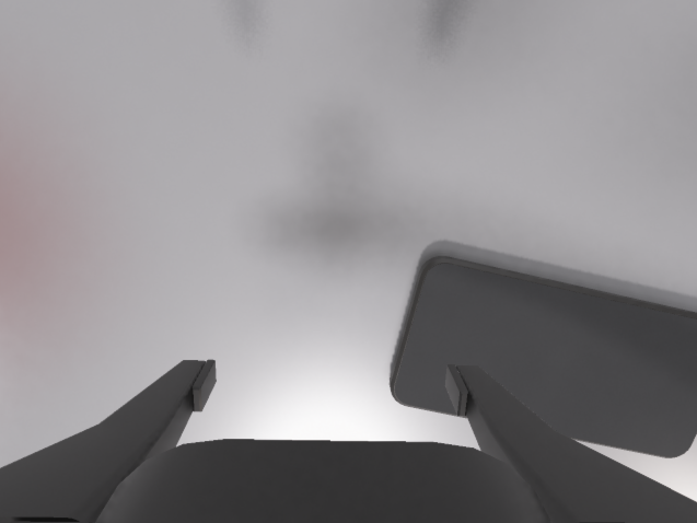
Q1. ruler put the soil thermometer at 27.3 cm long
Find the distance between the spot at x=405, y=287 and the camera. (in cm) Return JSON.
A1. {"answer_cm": 22}

